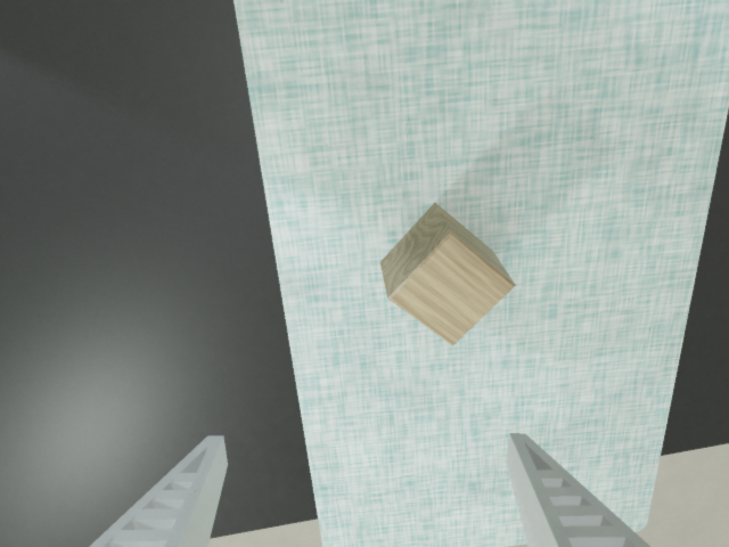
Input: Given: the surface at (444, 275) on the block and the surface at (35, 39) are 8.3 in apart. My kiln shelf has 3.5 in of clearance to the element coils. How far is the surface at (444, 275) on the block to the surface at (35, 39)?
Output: It comes to 8.3 in.
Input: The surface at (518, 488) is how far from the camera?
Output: 5.9 in from the camera.
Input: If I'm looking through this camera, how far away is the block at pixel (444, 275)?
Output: The depth is 10.4 in.
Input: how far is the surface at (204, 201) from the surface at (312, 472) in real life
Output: It comes to 7.5 in.
